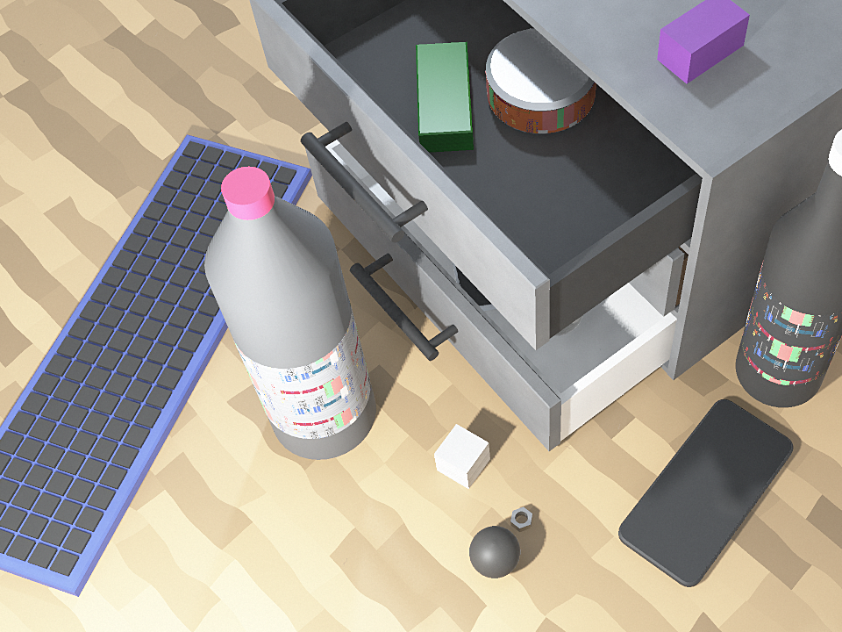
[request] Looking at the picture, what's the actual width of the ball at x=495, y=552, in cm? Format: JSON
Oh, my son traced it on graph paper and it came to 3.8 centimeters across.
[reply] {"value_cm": 3.8}
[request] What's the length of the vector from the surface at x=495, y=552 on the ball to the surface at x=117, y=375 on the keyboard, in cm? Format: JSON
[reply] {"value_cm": 36.2}
